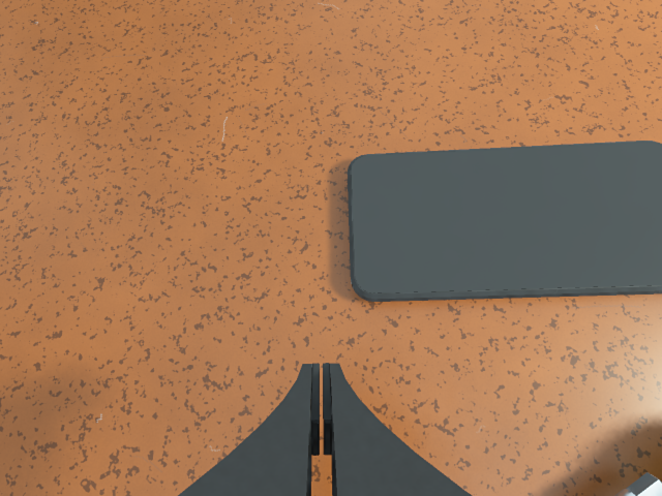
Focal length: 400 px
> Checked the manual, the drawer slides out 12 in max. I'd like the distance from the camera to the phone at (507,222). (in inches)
6.9 in.
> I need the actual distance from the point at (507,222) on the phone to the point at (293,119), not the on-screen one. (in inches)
4.8 in.
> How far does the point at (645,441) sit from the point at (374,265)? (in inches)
4.7 in.
